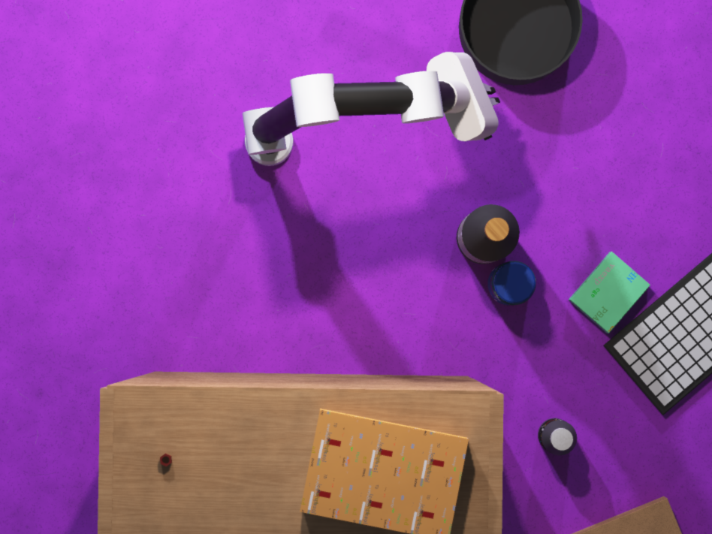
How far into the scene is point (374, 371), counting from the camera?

~3.1 m

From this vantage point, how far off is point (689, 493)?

~3.1 m

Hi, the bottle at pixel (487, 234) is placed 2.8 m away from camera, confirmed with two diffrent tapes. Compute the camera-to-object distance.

2.8 m

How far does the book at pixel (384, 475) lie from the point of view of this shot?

~2.46 m

